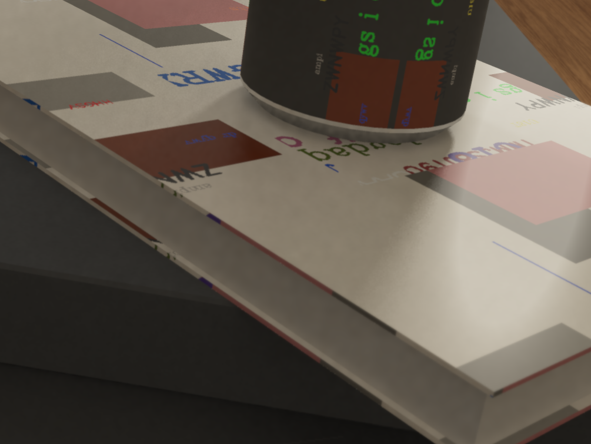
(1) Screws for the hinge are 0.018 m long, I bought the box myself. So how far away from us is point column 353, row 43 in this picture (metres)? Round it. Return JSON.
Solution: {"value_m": 0.24}
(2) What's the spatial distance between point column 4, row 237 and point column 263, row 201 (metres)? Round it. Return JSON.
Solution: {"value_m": 0.05}
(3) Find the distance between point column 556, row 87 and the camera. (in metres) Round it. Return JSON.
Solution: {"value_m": 0.44}
